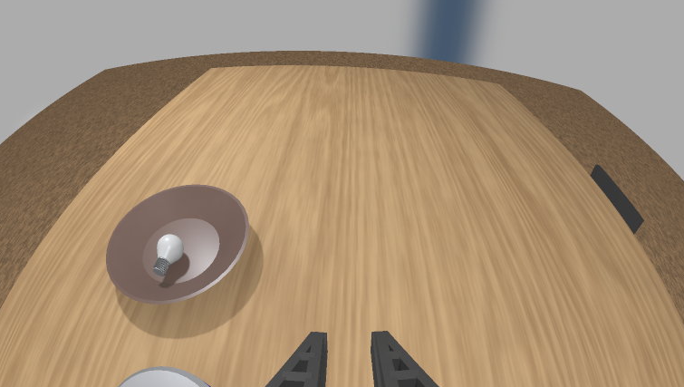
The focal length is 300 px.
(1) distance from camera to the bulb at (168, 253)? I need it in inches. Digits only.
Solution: 8.5
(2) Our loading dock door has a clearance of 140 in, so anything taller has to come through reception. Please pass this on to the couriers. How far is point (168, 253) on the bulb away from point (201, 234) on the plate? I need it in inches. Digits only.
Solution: 1.8
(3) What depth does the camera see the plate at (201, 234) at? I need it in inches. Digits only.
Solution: 10.2
